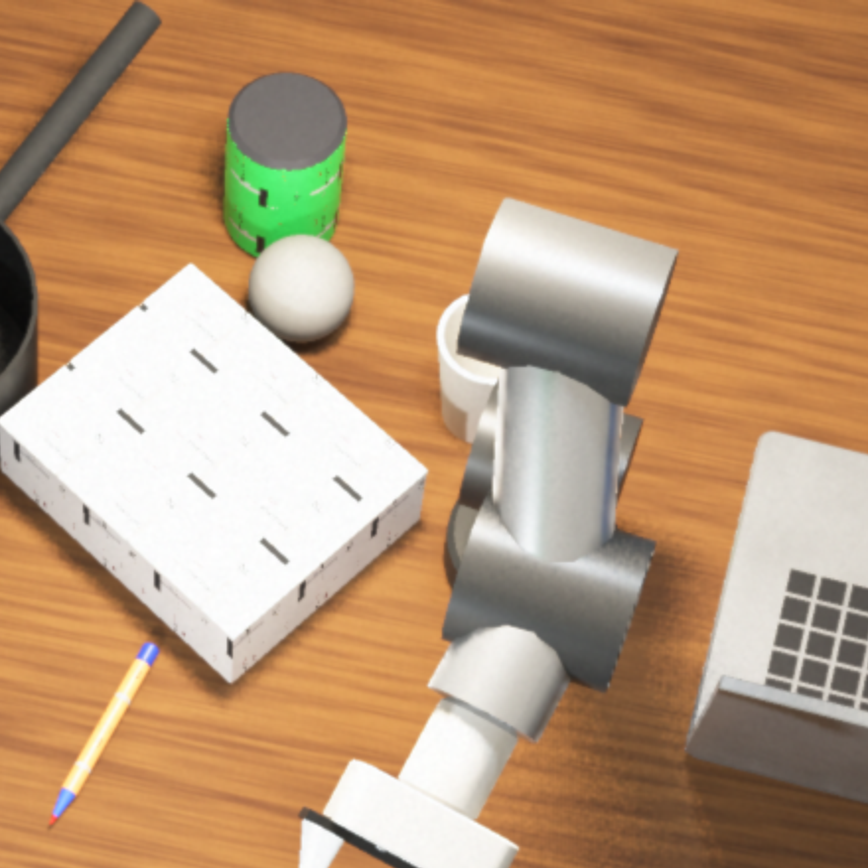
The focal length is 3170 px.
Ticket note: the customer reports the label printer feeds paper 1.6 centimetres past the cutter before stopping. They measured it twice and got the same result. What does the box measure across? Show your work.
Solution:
Depth ≈ 191.6 cm
Opposite edges: (85, 351), (339, 587)
Size in pixels = √((339 - 85)² + (587 - 351)²) = 347 px
Real size = depth × size in pixels / focal length = 191.6 × 347 / 3170 = 21.0 cm
